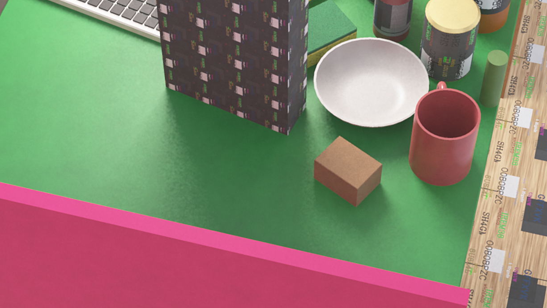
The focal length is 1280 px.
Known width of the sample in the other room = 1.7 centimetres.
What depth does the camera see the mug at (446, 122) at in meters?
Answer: 1.7
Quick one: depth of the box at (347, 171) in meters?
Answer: 1.65
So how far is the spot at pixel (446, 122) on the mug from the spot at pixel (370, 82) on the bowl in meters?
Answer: 0.14
